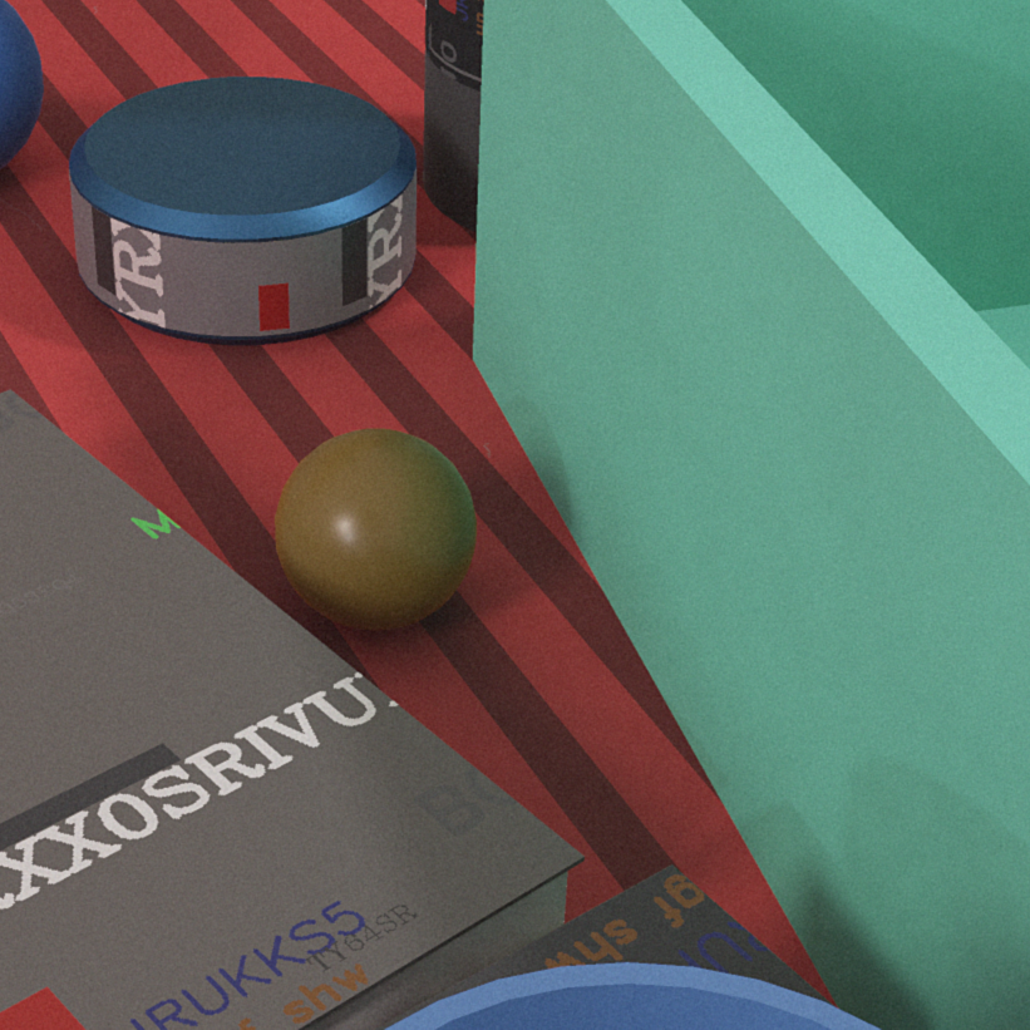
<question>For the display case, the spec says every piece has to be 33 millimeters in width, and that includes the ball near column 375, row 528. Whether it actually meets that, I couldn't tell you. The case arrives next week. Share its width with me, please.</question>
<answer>38 millimeters</answer>
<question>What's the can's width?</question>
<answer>82 millimeters</answer>
